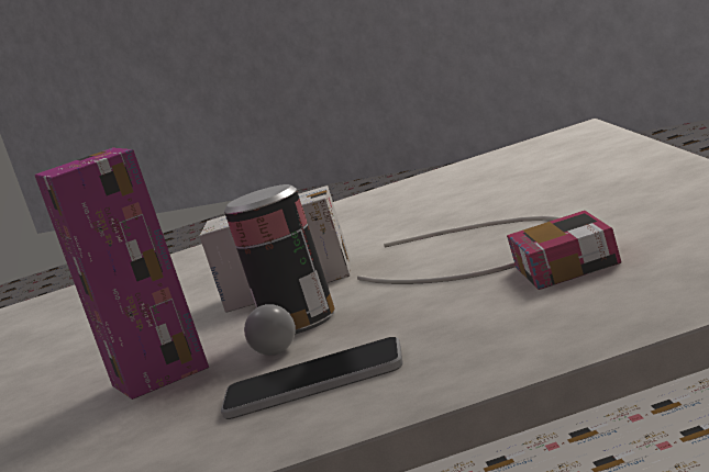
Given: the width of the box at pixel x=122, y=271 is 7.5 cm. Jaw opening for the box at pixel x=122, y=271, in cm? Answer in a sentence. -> You said it's 7.5 cm.
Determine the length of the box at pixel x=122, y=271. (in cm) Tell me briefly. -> 17.6 cm.
